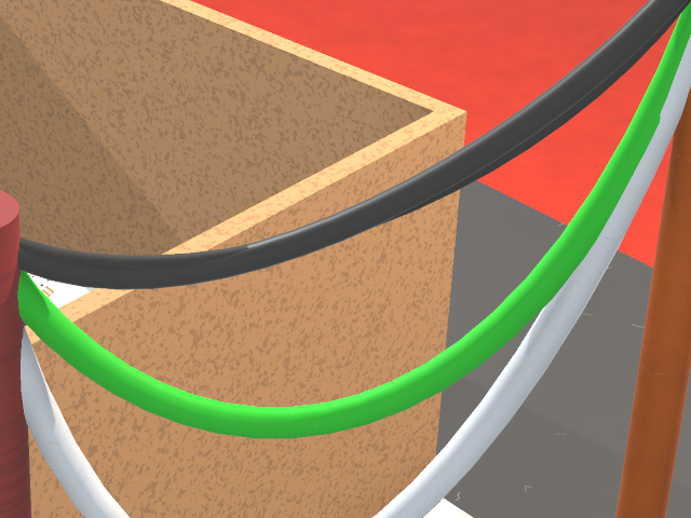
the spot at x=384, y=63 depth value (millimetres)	3361
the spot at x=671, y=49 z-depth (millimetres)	557
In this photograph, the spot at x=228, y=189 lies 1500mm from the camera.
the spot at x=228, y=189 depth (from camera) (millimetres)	1500
